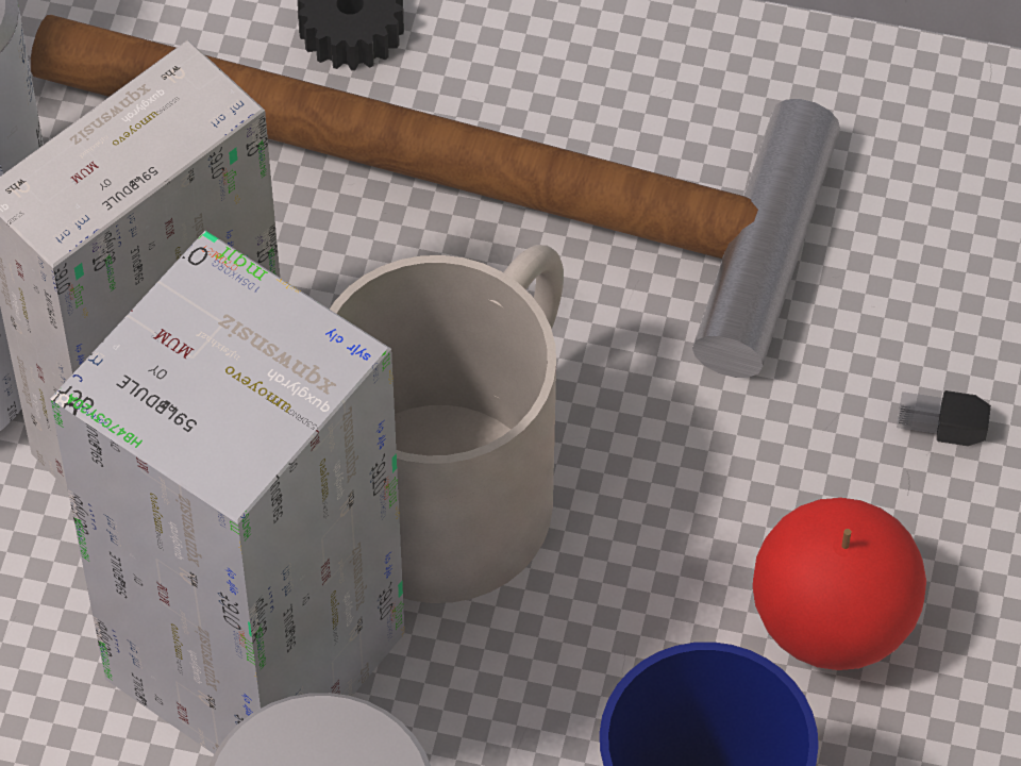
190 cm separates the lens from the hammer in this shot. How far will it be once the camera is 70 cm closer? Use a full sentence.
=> That would be 120 cm.
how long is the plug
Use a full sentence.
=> The true length of the plug, not its pixel size, is 4.3 cm.
